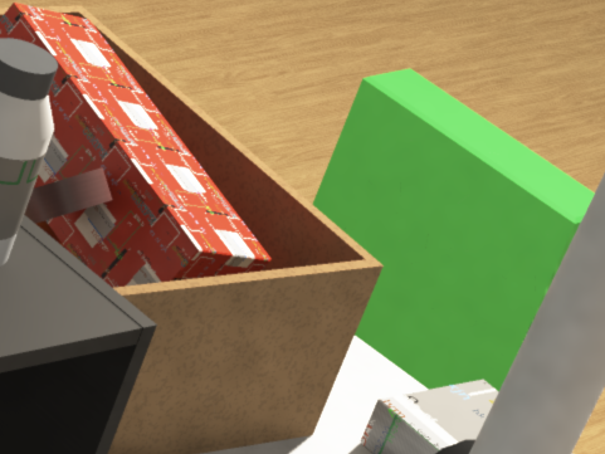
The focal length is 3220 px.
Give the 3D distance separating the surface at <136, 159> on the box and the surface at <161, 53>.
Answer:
2.71 m
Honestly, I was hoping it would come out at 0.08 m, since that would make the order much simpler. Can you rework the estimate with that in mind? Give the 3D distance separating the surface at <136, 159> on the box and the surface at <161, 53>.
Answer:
2.71 m
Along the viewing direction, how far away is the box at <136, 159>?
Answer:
1.83 m
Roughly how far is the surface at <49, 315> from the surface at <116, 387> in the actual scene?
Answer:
0.05 m
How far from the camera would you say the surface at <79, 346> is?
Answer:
1.37 m
